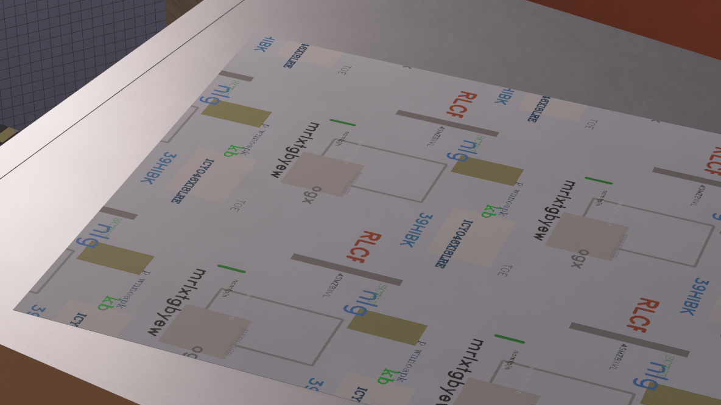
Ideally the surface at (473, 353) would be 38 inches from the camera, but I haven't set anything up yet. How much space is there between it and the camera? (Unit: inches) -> 30.8 inches
